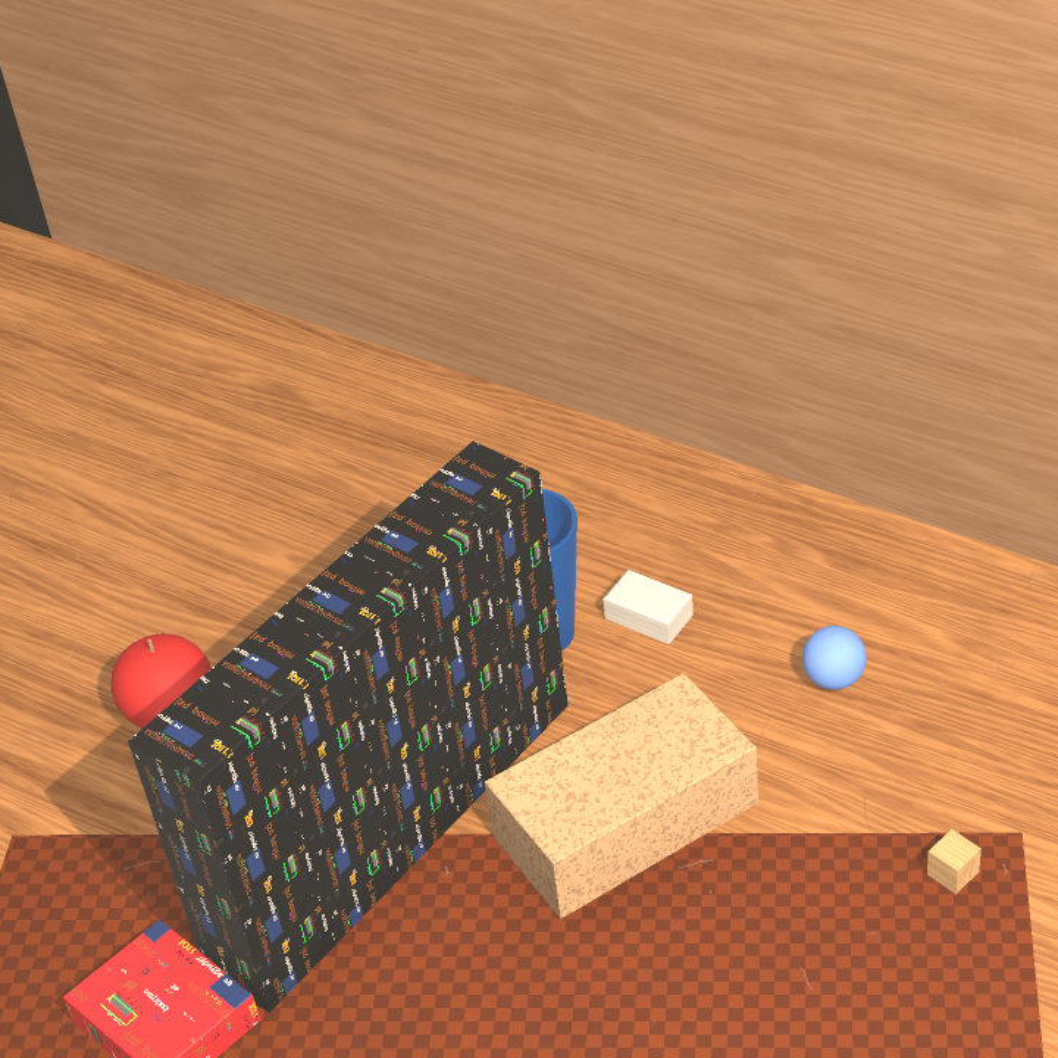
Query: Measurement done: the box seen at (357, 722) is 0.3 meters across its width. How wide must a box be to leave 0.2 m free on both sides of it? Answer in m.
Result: 0.7 m
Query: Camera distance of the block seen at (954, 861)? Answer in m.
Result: 1.3 m
